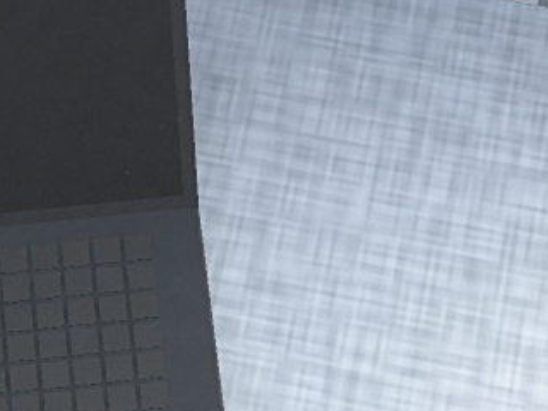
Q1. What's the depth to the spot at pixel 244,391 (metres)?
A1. 1.2 m.

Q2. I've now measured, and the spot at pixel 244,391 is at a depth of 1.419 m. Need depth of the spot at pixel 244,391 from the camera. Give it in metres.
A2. 1.419 m.

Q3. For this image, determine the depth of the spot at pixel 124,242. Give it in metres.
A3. 1.445 m.

